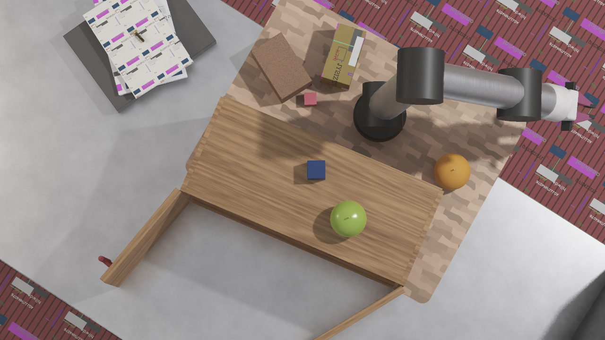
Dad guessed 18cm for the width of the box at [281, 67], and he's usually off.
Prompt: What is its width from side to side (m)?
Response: 0.08 meters

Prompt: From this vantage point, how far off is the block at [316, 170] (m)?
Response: 3.23 meters

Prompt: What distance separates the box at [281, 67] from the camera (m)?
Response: 3.48 meters

